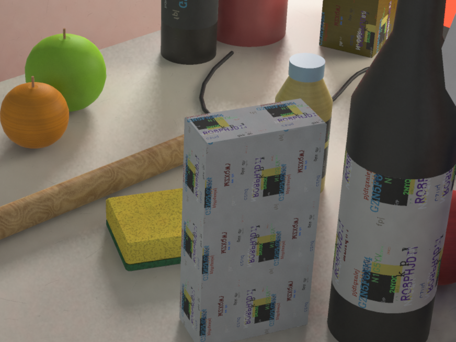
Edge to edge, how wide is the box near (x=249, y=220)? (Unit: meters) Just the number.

0.095

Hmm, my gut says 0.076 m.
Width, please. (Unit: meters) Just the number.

0.095

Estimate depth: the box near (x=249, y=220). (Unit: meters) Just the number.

0.832

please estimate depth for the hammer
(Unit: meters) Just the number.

0.992

